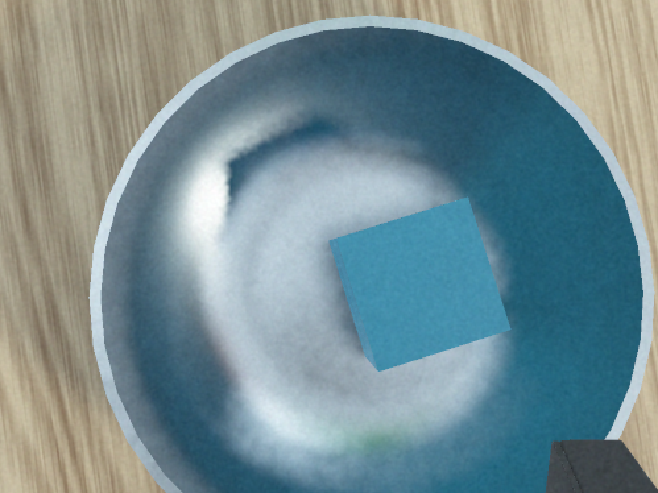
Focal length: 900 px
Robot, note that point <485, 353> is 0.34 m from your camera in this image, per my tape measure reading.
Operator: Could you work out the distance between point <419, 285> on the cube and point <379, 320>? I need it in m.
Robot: Approximately 0.018 m
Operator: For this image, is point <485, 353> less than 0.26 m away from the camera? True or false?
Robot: False
